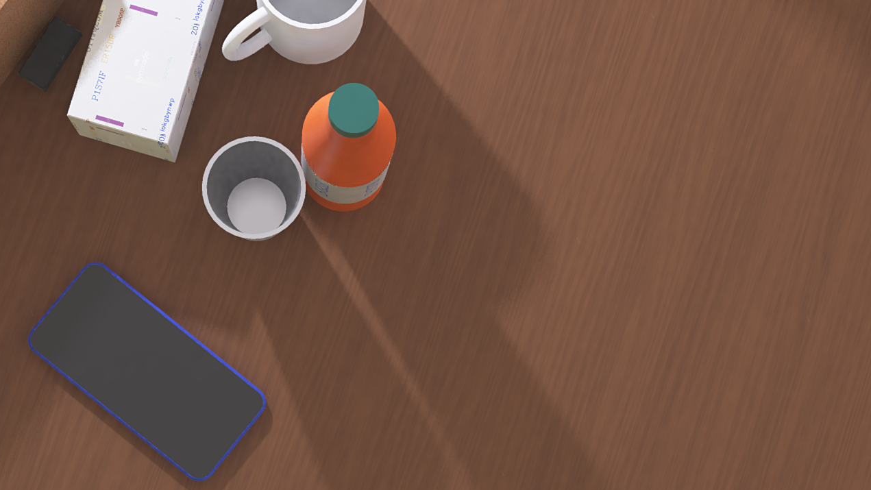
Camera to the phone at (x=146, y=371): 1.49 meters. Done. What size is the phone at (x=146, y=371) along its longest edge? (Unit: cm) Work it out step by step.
Distance ≈ 149.0 cm (from the question)
Endpoints: (57, 299), (236, 443)
Span in the image = √((236 - 57)² + (443 - 299)²) = 230 px
Focal length ≈ 1850 px
Real span = distance · span in the image / focal length = 149.0 · 230 / 1850 = 18.5 cm
